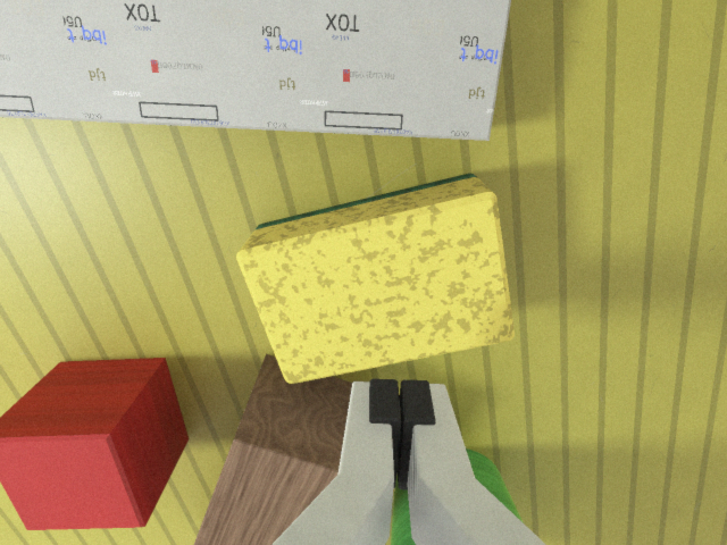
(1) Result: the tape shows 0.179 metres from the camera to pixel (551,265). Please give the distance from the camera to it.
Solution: 0.179 metres
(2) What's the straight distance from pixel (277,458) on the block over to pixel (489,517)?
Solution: 0.092 metres
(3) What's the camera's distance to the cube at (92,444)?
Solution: 0.157 metres
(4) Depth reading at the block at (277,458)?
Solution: 0.155 metres
